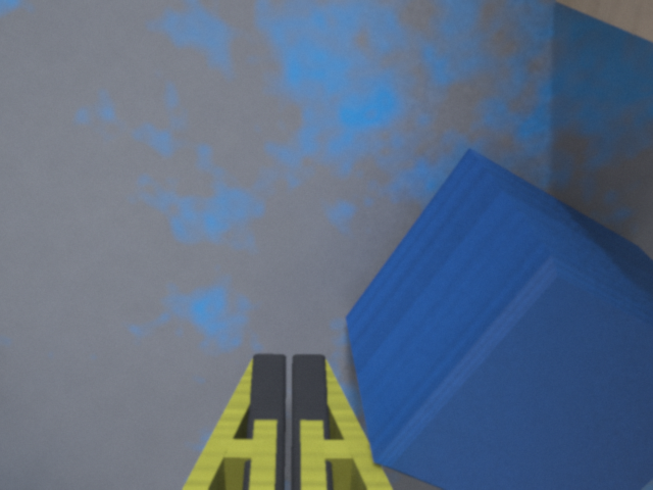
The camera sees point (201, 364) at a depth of 130 millimetres.
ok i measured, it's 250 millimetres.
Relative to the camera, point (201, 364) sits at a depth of 250 millimetres.
